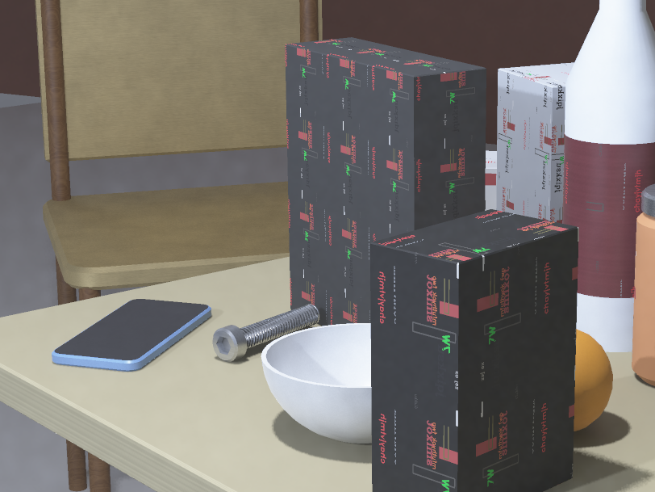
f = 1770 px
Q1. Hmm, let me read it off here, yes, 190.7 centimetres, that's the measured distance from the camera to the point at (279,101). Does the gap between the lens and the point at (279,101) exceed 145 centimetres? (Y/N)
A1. Y

